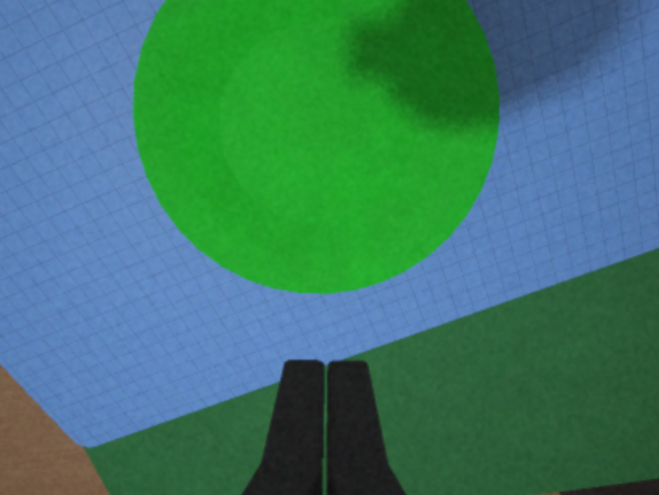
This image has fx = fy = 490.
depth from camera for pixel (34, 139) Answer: 336 mm
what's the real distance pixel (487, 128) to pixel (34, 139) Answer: 303 mm
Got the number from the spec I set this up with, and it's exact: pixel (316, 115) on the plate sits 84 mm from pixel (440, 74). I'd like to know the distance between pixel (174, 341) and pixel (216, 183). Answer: 149 mm
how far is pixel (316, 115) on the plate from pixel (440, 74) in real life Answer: 84 mm
